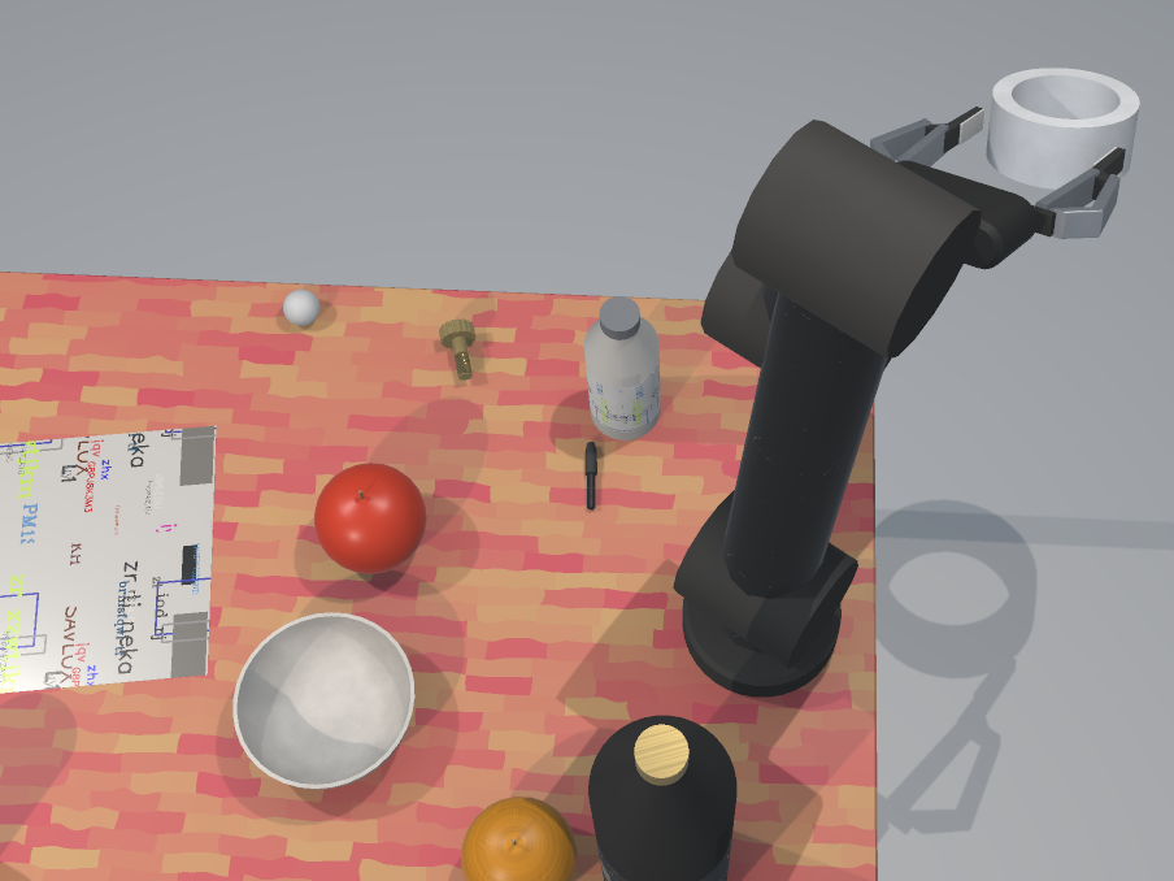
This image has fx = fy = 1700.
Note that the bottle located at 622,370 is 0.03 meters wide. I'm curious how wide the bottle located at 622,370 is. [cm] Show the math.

Real span = 3.0 cm (as stated)
There's nothing to calculate: the width is 3.0 cm.
